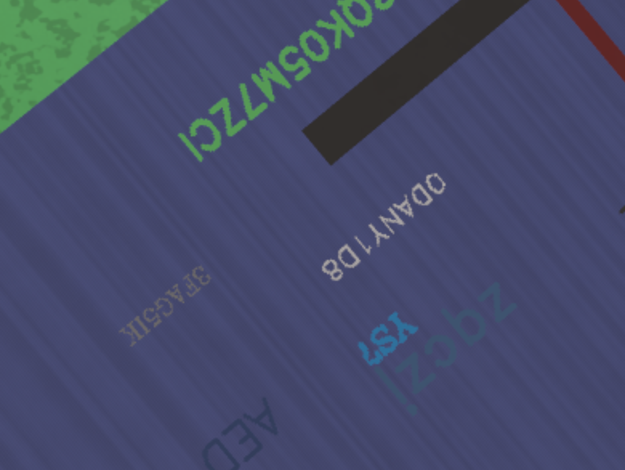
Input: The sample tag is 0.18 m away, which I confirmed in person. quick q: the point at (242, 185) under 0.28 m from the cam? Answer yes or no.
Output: No.
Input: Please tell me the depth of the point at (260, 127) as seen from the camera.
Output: Somewhere near 0.39 m.
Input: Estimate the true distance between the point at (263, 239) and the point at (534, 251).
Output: The distance is about 0.03 m.
